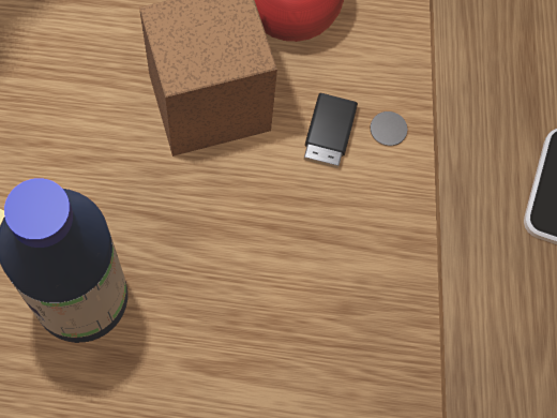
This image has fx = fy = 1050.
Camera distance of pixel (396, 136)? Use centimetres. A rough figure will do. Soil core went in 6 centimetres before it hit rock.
68 centimetres
